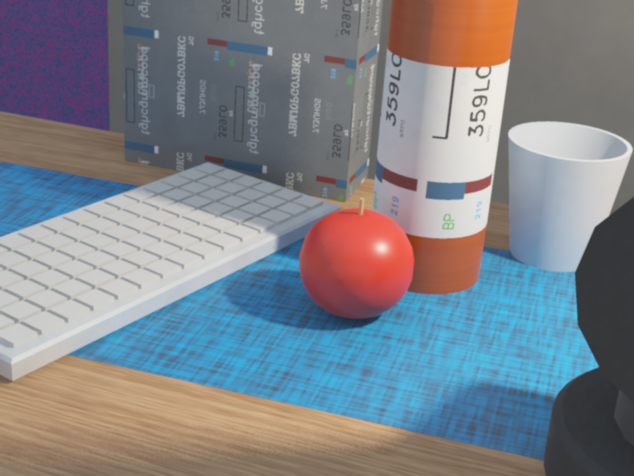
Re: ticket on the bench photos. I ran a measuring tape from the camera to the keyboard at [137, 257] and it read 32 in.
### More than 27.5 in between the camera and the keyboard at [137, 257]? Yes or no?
Yes.

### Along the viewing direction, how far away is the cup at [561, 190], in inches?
33.4 in.

